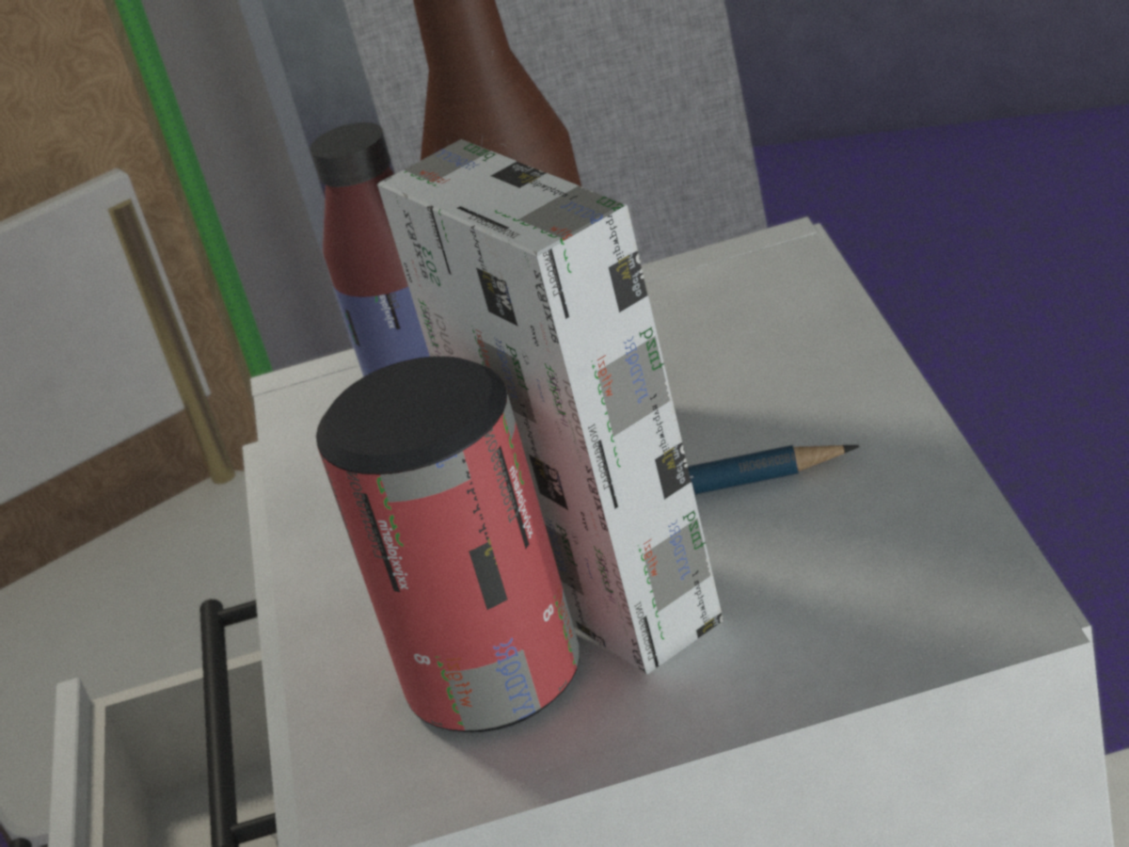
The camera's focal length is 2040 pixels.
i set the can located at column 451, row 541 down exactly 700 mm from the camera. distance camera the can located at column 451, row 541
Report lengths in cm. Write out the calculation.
Depth ~ 70.0 cm, as given
No estimate is needed, so the answer is 70.0 cm.
